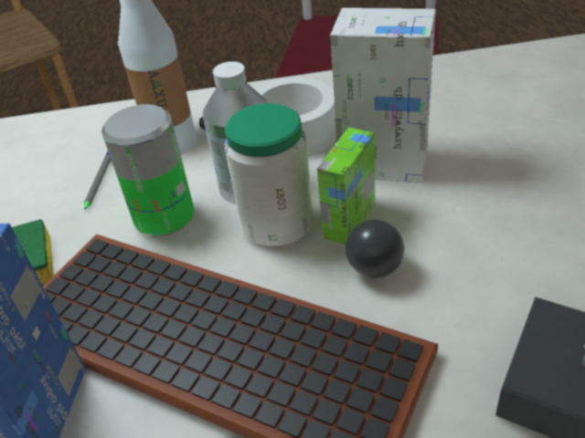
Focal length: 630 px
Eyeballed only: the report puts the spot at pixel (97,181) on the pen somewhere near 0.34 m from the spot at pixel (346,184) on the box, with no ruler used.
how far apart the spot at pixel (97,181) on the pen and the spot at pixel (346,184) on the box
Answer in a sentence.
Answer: It comes to 0.312 m.
